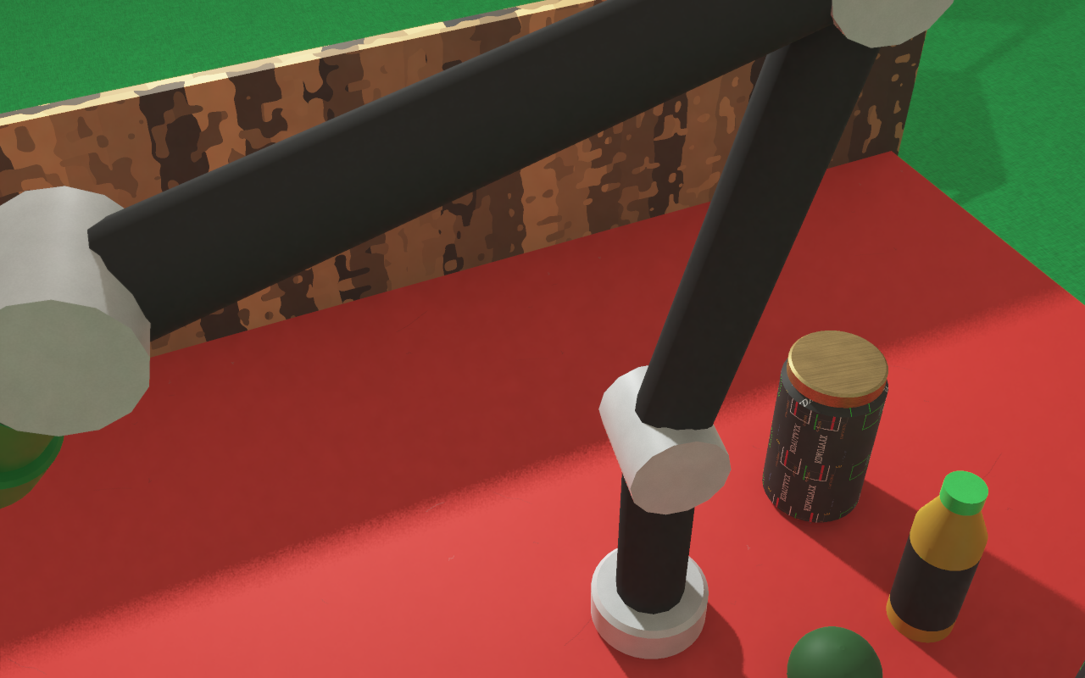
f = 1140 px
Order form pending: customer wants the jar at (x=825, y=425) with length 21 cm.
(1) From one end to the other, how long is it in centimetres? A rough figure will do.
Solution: 16 cm.
